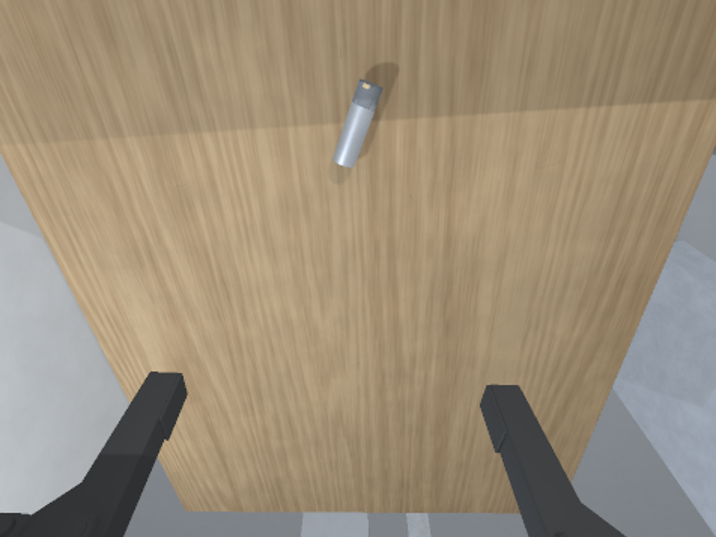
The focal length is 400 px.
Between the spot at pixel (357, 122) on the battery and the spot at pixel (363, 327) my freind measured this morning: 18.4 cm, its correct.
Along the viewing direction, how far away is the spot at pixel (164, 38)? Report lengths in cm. About 23.8 cm
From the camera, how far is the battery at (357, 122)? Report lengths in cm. About 25.2 cm
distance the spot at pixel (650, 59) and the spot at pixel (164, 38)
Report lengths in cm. About 29.7 cm
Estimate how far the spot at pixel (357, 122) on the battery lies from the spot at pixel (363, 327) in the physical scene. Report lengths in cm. 18.4 cm
